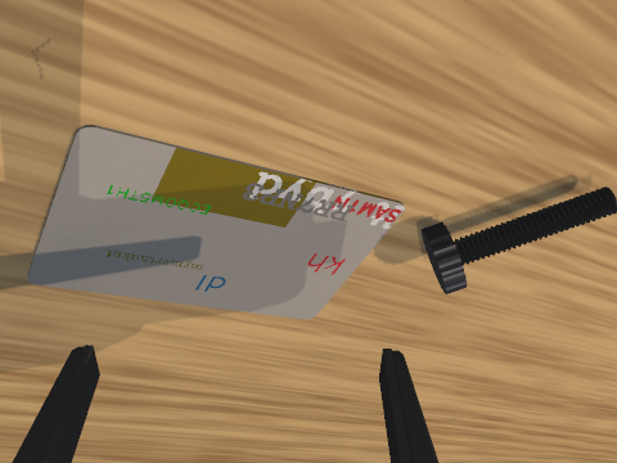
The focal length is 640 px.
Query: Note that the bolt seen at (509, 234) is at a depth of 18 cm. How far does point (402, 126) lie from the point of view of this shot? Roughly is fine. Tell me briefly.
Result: The camera is 16 cm from point (402, 126).
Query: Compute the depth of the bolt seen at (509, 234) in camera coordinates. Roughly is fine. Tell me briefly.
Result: 18 cm, going by the figure you gave.
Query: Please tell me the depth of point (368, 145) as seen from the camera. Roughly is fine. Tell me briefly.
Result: That's 16 cm.
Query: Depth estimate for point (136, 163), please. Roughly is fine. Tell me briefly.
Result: Depth: 14 cm.
